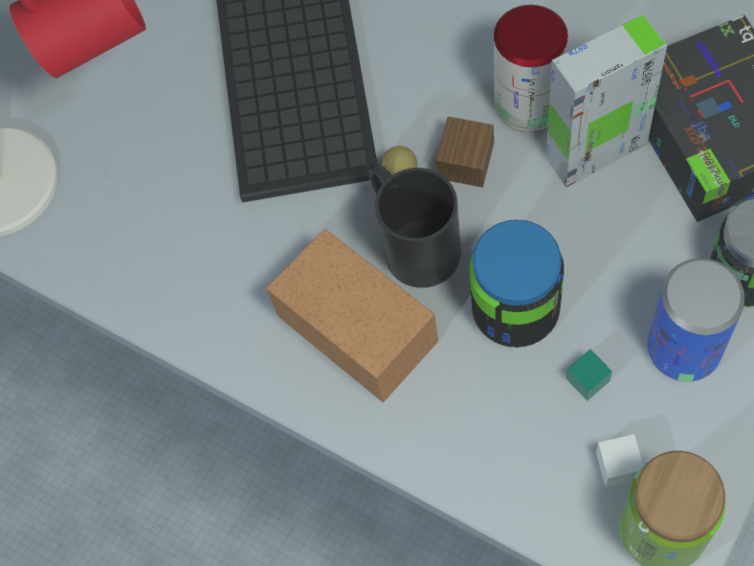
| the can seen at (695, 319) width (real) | 0.063 meters |
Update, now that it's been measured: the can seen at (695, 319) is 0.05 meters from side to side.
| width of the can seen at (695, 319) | 0.05 meters |
